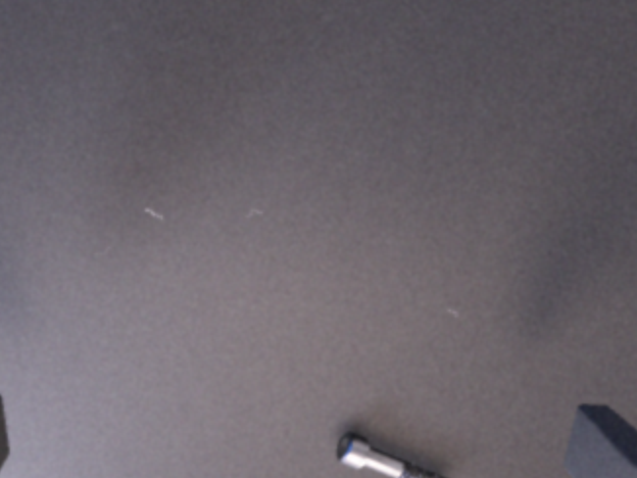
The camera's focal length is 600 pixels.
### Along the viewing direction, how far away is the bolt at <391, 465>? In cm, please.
About 14.7 cm

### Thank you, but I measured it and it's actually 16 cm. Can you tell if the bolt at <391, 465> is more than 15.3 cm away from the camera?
Yep

